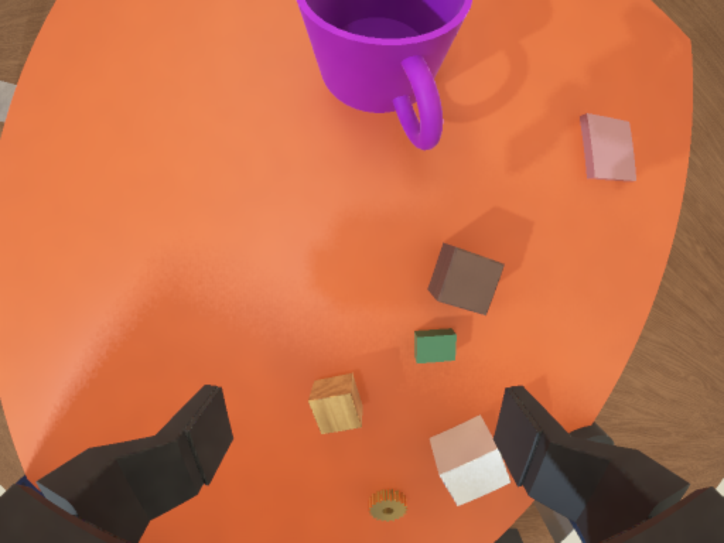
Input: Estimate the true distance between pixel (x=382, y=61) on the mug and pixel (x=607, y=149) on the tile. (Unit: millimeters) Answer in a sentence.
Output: It's about 179 millimetres.
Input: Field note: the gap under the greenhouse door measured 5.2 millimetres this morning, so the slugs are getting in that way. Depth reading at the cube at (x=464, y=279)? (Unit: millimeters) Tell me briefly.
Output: Depth: 169 millimetres.
